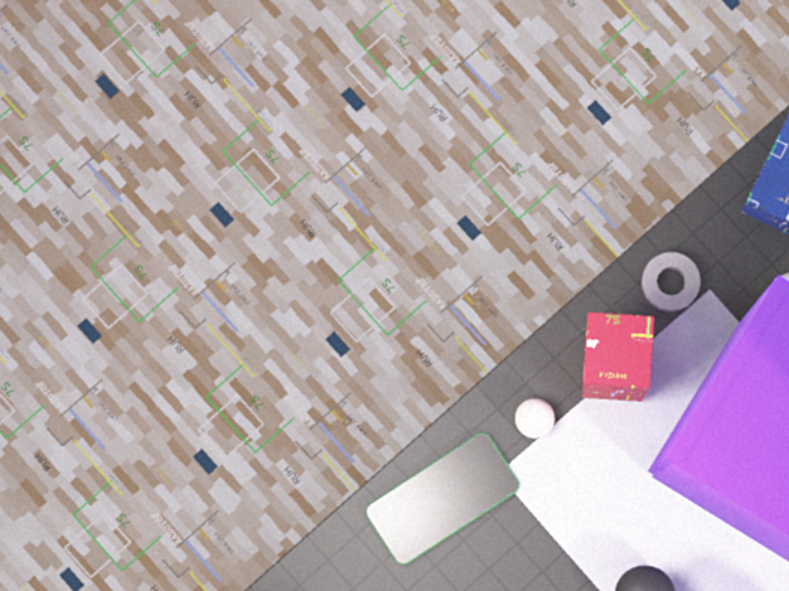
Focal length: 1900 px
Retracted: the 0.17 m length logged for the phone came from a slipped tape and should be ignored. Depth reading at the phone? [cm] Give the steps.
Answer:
True size ≈ 15.9 cm
Endpoints: (382, 538), (503, 458)
Apparent size = √((503 − 382)² + (538 − 458)²) = 145 px
Depth = focal length × true size / apparent size = 1900 × 15.9 / 145 = 208.3 cm
